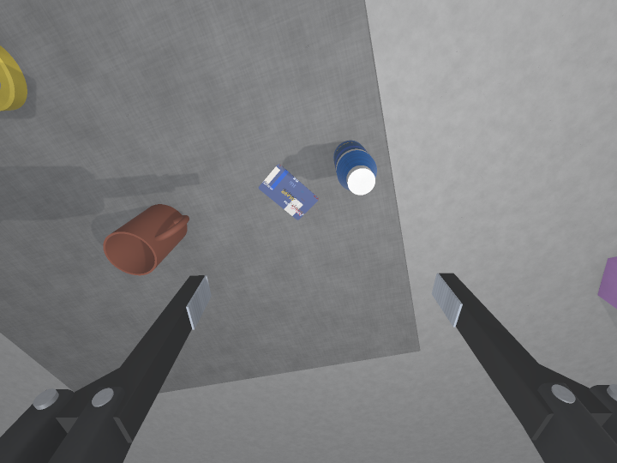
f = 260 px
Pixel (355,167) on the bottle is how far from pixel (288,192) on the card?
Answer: 6.2 inches
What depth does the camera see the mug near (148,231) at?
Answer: 14.5 inches
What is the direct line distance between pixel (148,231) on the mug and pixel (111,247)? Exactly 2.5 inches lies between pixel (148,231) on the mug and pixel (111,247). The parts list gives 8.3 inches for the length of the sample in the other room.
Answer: 2.5 inches
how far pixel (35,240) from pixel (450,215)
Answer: 60 inches
